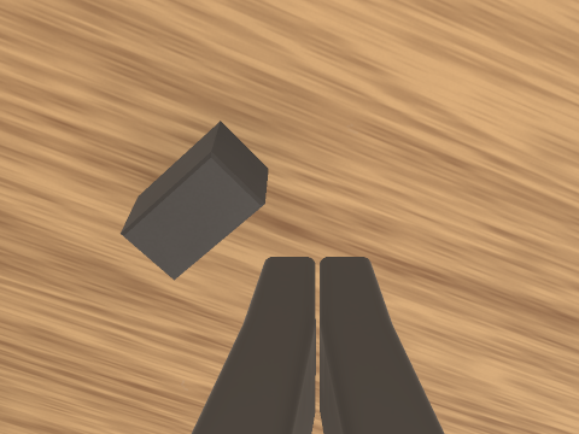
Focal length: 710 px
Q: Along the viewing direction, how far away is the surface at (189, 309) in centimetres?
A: 22.6
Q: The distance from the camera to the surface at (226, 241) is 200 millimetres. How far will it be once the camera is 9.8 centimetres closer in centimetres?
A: 10.2
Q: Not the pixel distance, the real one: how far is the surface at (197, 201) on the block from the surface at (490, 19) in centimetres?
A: 8.3
